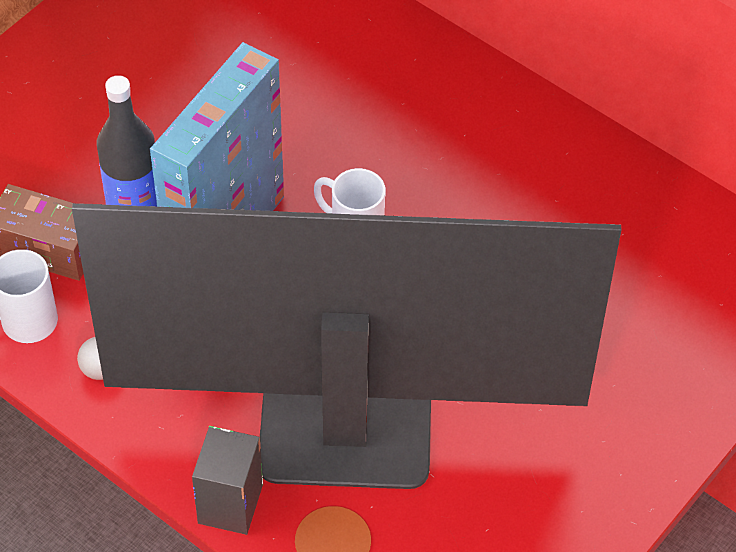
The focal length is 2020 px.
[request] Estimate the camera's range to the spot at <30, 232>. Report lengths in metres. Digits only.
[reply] 2.7
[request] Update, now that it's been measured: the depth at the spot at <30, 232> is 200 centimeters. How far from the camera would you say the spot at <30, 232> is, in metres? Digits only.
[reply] 2
